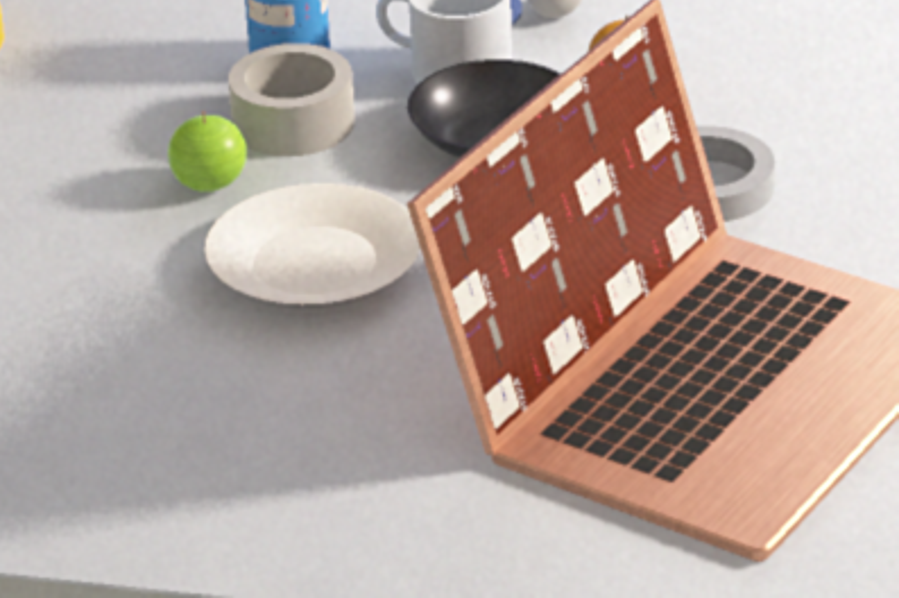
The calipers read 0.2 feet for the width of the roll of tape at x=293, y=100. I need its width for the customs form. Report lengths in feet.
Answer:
0.2 feet
